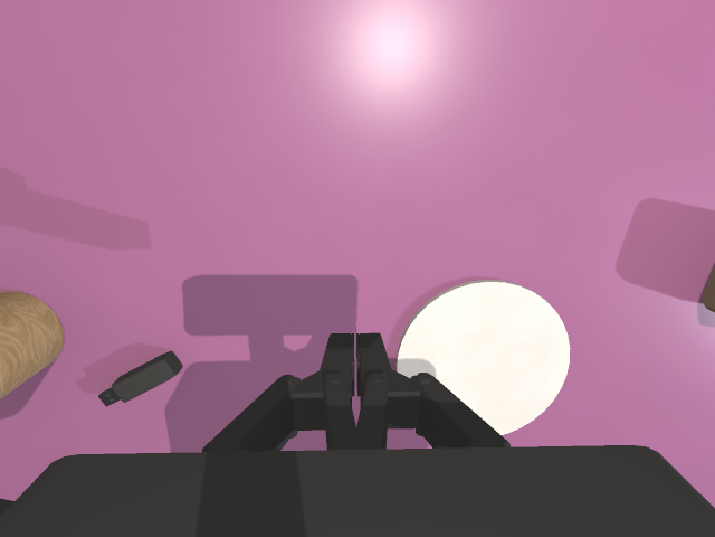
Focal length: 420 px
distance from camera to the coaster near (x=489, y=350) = 24.5 centimeters.
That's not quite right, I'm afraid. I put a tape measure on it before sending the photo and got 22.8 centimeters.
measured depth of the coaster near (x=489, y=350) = 22.8 centimeters.
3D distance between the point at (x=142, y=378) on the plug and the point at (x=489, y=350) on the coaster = 18.3 centimeters.
